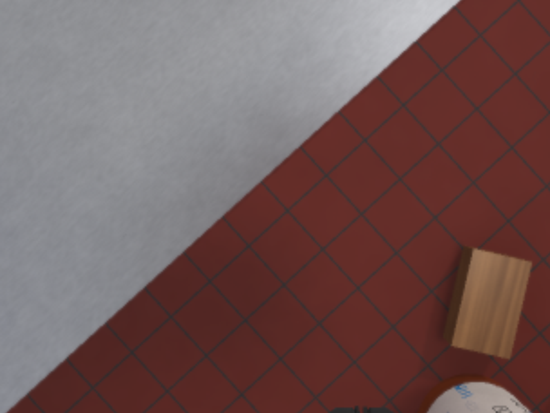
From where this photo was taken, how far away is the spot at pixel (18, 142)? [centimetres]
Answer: Approx. 109.2 cm
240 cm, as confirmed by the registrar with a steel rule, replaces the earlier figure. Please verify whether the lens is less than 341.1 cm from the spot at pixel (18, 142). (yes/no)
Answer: Yes
